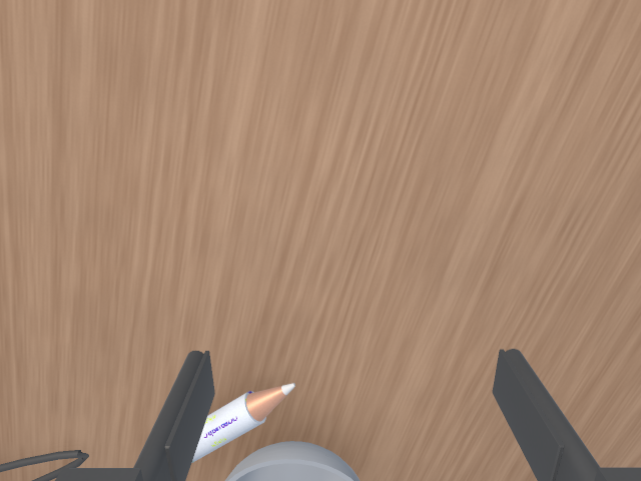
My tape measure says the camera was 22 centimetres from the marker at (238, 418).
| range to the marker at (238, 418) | 22 centimetres |
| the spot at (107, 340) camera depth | 22.2 centimetres |
